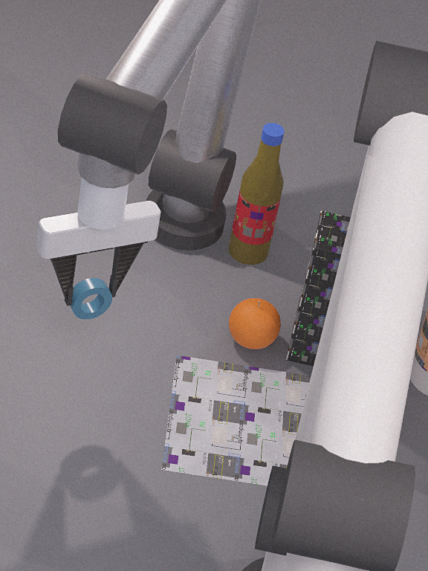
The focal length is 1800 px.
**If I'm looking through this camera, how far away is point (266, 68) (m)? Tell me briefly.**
Roughly 3 metres.

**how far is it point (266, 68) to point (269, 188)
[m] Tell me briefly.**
0.5 metres

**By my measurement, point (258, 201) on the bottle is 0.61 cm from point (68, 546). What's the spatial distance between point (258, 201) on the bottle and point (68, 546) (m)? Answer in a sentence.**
I think there's been a mix-up: it looks like 0.61 metres, not 0.61 cm.

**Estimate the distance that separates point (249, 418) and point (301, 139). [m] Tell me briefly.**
Roughly 0.62 metres.

